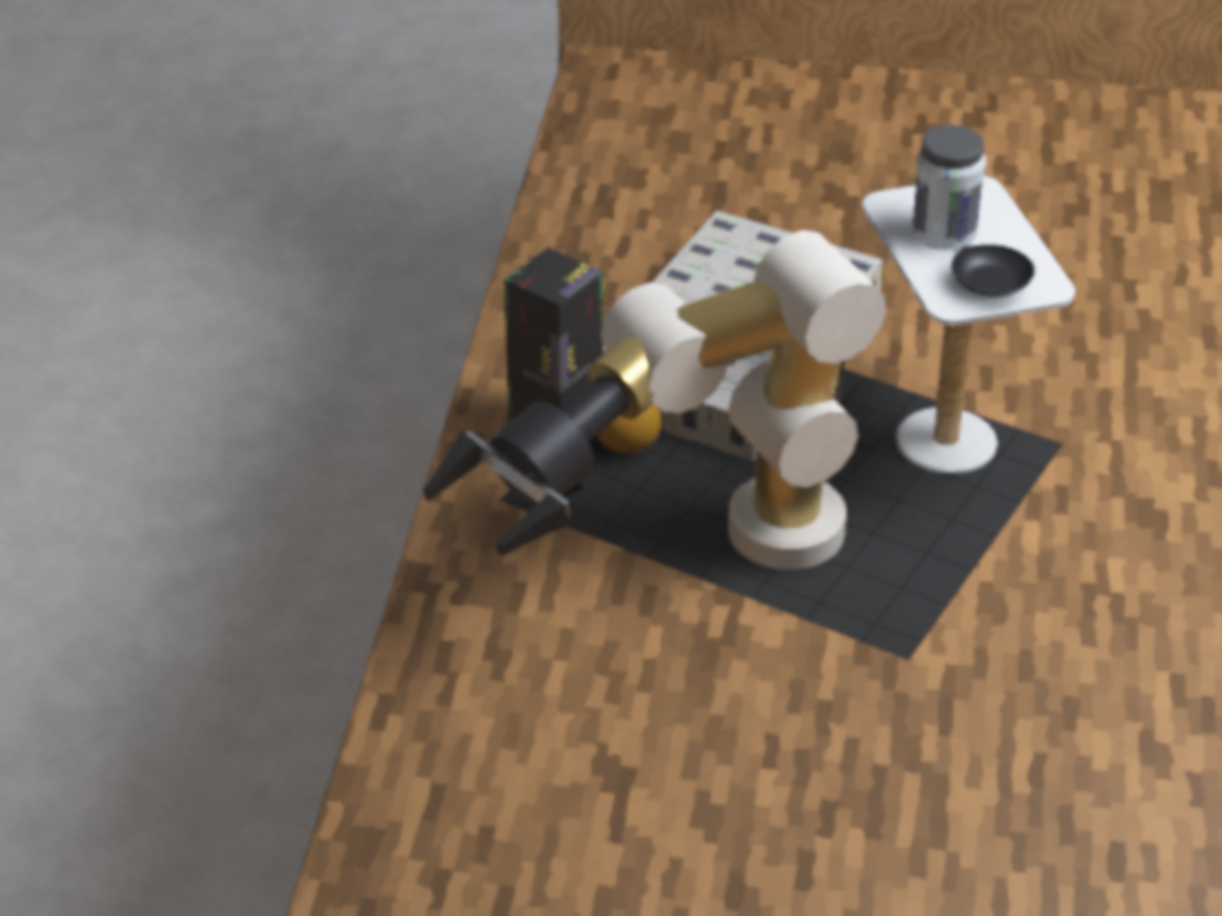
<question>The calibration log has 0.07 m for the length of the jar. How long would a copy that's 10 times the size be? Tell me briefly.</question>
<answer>That comes to 0.7 m.</answer>
